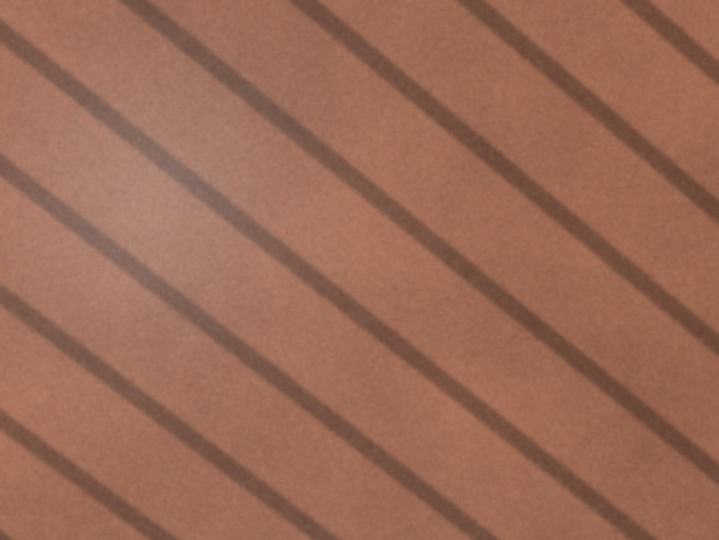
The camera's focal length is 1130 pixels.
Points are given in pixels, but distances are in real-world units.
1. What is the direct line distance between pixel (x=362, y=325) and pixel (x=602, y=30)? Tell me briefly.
The distance from pixel (x=362, y=325) to pixel (x=602, y=30) is 86 millimeters.
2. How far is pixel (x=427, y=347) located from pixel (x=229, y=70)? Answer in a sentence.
Taking depth into account, pixel (x=427, y=347) and pixel (x=229, y=70) are 78 millimeters apart.
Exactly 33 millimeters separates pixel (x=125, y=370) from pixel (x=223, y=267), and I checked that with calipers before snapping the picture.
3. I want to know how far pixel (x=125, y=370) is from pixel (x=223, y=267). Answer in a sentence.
A straight line from pixel (x=125, y=370) to pixel (x=223, y=267) would be 33 millimeters long.
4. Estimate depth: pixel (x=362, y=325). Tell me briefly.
The range from the camera to pixel (x=362, y=325) is 265 millimeters.
